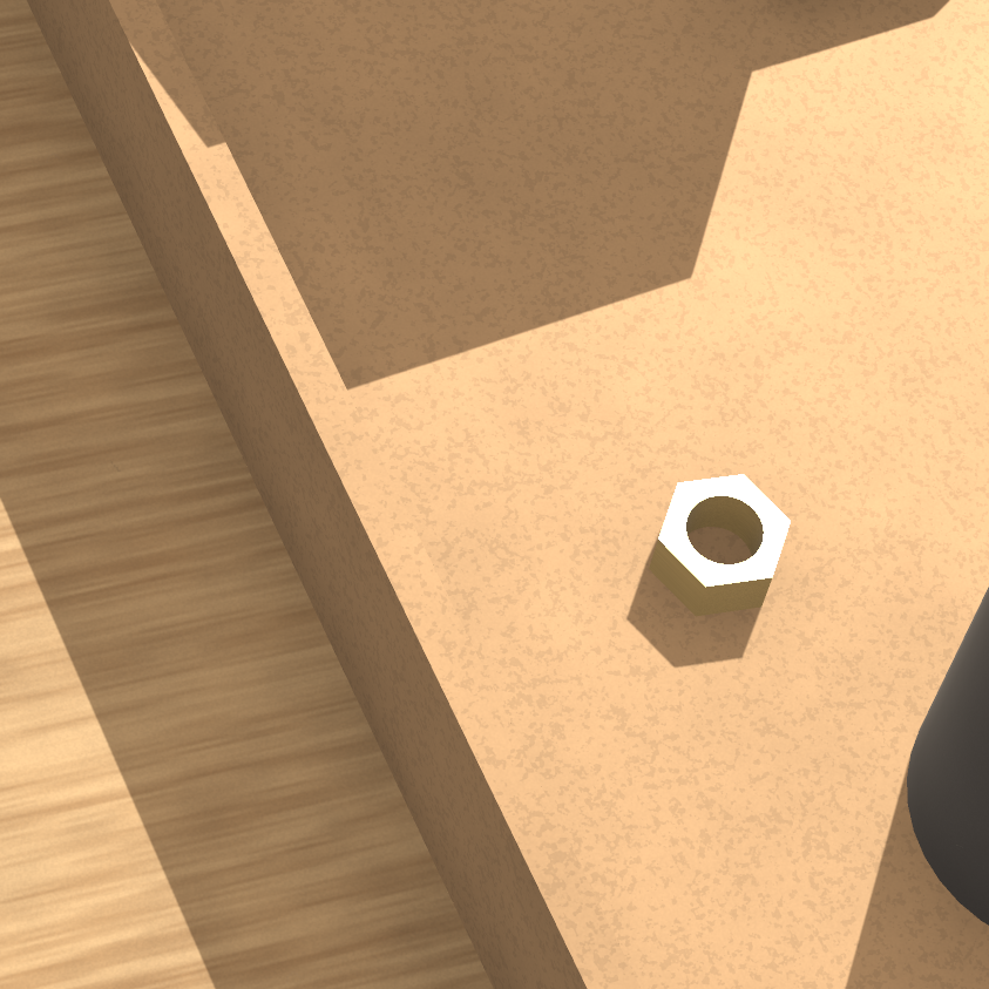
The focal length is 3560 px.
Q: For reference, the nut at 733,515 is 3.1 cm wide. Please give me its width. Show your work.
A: Real span = 3.1 cm (from the question)
Answer: 3.1 cm
